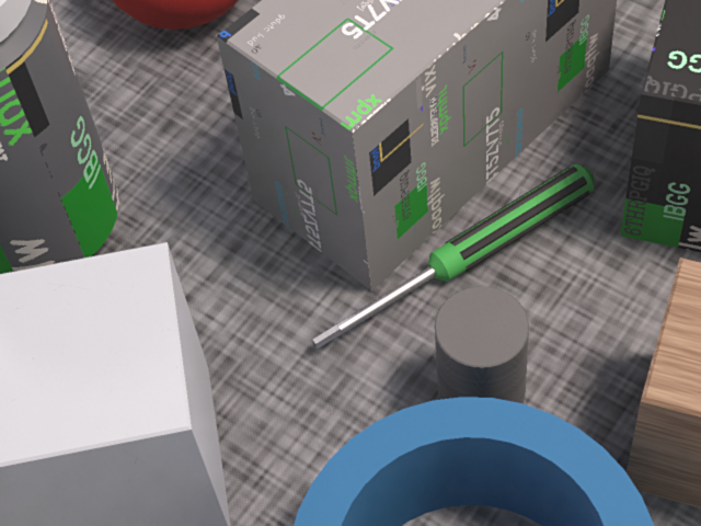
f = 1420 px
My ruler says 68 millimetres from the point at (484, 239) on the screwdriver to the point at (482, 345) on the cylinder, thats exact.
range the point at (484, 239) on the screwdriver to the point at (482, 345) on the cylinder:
68 millimetres
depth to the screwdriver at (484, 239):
493 millimetres
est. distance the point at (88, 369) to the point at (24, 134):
89 millimetres
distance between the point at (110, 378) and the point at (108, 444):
20 millimetres
